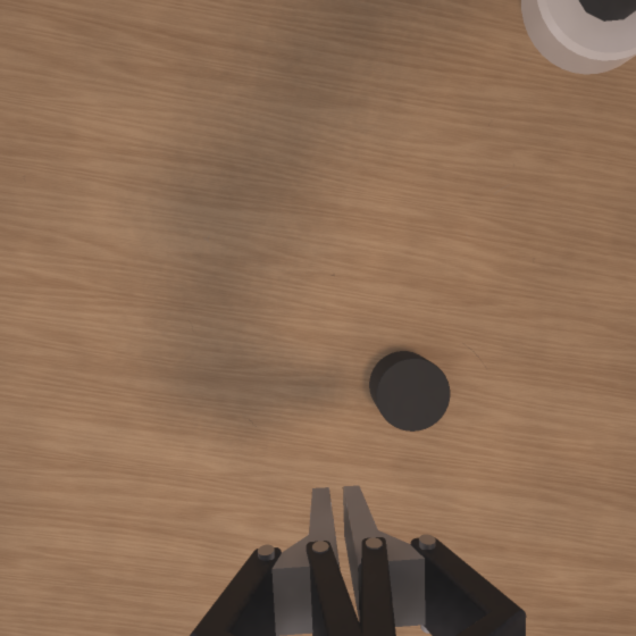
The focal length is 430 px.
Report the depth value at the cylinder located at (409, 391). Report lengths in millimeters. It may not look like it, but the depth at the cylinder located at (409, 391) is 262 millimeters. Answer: 262
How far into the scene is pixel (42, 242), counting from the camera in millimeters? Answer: 276
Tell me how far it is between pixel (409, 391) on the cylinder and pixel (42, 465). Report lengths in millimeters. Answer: 246
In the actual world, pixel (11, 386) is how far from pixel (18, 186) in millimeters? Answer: 129
